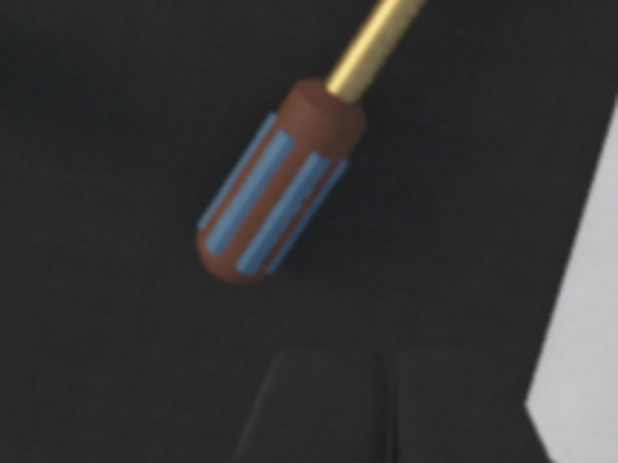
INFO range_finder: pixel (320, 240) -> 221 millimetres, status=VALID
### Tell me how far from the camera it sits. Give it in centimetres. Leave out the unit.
22.1

